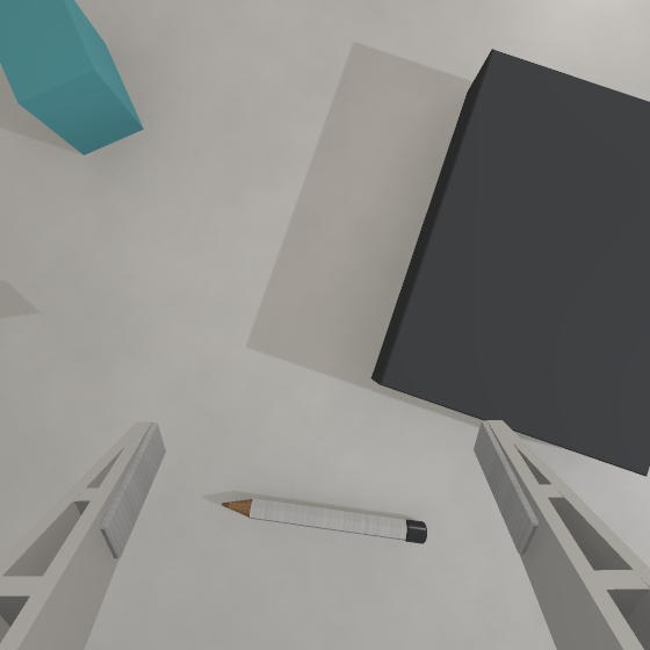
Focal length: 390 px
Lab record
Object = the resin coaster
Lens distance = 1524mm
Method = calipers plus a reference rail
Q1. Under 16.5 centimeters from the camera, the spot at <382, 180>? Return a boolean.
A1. false

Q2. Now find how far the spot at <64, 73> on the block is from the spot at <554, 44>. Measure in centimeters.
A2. 25.4

